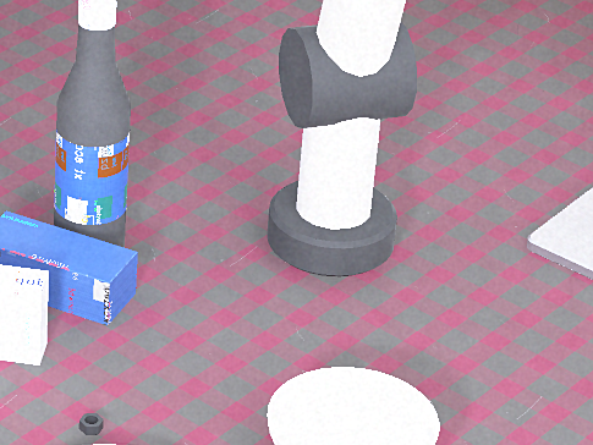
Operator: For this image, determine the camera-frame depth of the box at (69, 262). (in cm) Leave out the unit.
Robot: 203
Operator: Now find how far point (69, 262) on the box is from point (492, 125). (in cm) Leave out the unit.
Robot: 49
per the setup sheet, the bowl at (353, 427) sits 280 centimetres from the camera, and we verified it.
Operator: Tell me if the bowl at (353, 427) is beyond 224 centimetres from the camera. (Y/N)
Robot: Y
